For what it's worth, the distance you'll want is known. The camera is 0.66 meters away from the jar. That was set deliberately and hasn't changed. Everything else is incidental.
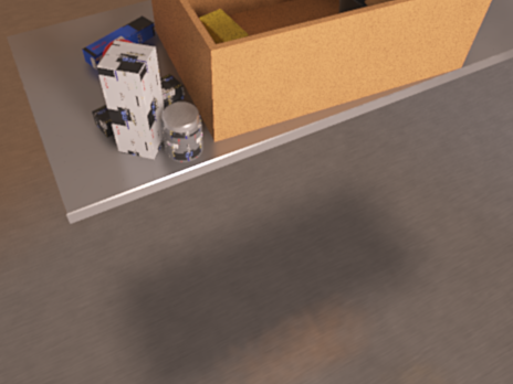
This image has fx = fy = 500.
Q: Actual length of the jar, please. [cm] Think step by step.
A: Depth = 66.0 cm, as given
Opposite edges: (179, 103), (185, 161)
Apparent size = √((185 - 179)² + (161 - 103)²) = 58 px
Physical size = depth × apparent size / focal length = 66.0 × 58 / 500 = 7.7 cm
